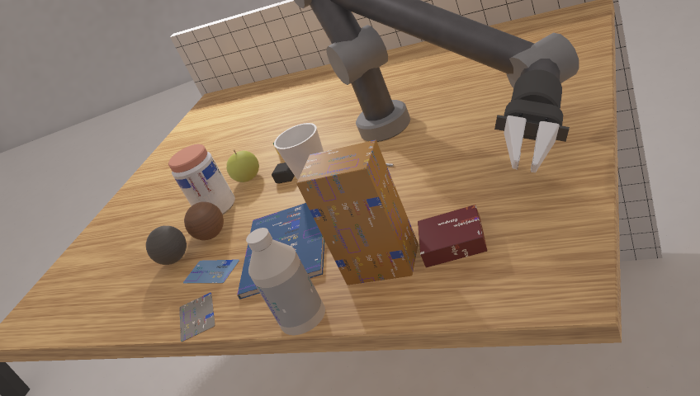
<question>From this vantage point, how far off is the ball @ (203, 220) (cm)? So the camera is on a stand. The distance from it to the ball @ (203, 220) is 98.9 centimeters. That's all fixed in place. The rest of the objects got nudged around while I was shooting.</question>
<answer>98.9 centimeters.</answer>
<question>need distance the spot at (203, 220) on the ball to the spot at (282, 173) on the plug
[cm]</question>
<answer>~15.3 centimeters.</answer>
